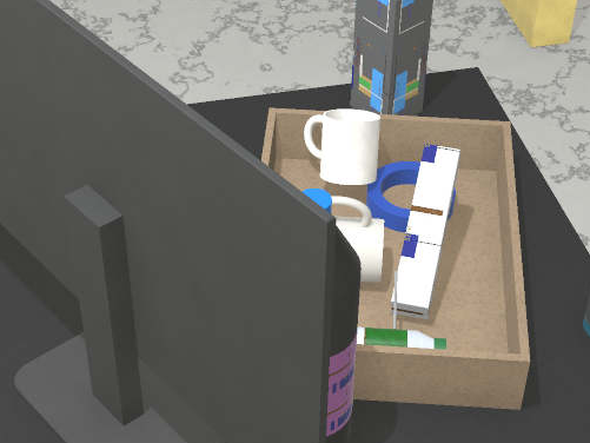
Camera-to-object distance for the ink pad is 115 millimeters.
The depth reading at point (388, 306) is 1422 millimeters.
